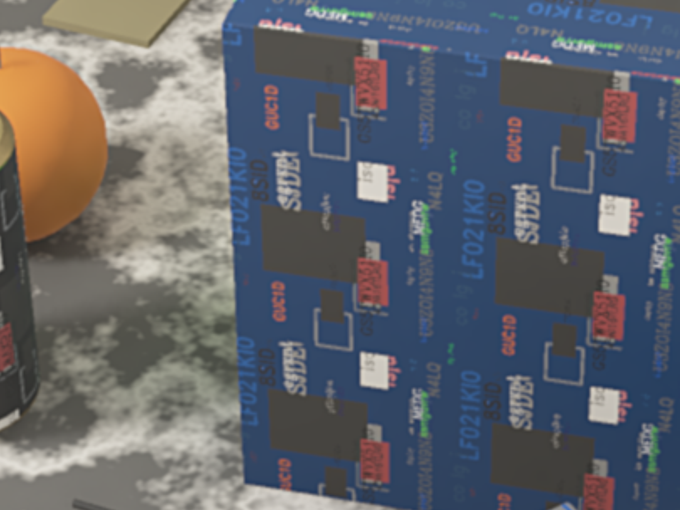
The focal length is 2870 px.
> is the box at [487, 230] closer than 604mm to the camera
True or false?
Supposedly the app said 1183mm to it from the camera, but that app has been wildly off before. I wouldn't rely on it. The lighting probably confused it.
false
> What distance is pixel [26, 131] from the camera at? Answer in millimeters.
About 1131mm from the camera.
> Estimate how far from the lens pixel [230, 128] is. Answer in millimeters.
Depth: 961mm.
